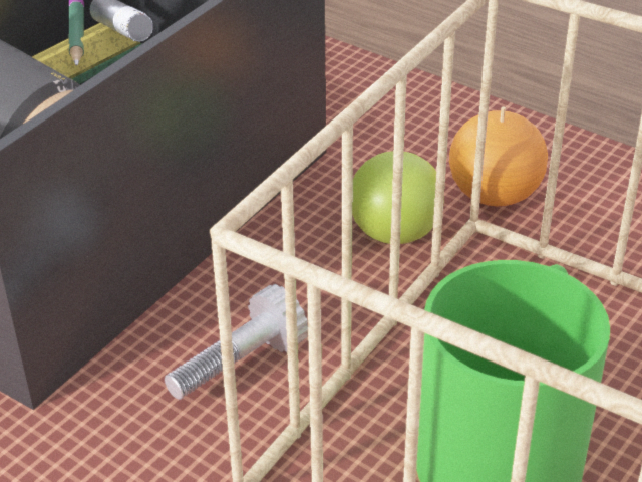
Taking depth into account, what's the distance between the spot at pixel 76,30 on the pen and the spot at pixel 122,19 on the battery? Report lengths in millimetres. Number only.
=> 49
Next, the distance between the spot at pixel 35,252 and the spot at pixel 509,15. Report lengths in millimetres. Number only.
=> 2235
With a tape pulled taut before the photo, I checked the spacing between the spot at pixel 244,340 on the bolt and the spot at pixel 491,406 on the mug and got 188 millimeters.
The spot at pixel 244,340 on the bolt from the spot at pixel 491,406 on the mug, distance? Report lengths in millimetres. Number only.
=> 188
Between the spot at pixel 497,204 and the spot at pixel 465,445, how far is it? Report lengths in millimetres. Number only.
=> 271
